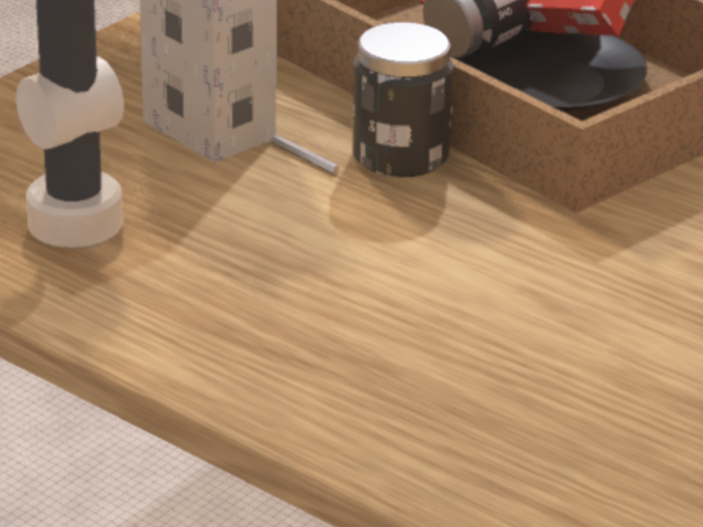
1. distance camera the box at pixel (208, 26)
about 1.8 m
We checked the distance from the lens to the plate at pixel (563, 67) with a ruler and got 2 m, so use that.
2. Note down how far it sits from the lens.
2 m
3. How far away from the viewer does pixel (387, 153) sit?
about 1.8 m
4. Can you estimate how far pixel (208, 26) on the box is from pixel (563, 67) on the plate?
about 0.4 m
